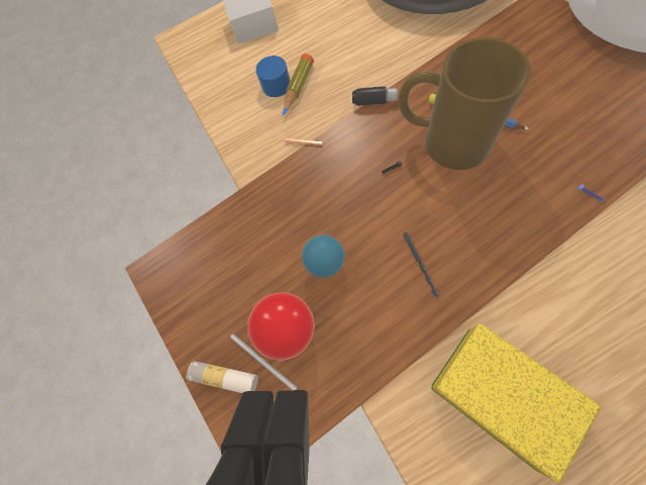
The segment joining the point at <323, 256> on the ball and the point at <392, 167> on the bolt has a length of 14.1 centimeters.
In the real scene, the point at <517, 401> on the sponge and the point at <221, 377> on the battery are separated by 25.4 centimeters, point to point.
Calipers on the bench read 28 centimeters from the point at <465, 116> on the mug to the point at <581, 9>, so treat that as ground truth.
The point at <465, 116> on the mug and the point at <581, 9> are 28 centimeters apart.
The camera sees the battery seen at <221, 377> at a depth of 34.1 centimeters.
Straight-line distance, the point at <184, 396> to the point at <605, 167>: 111.5 centimeters.
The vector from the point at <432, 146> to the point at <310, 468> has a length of 91.8 centimeters.
